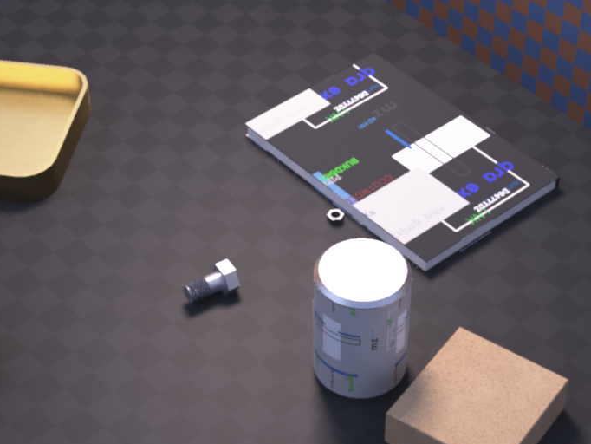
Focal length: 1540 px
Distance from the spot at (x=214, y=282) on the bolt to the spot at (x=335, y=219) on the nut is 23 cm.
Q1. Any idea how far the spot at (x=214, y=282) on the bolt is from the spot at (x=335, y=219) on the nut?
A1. It's 23 cm.

